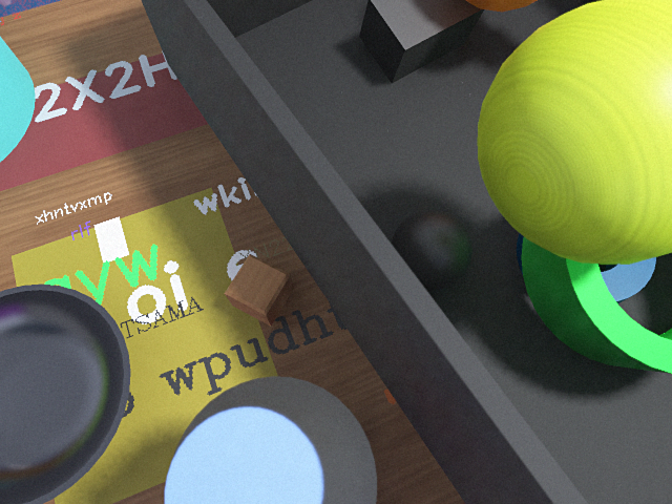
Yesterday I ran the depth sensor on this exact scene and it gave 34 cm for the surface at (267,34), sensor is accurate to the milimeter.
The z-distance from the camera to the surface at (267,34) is 34 cm.
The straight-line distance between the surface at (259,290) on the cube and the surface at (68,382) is 10.3 cm.
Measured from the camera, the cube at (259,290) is 25.2 cm away.
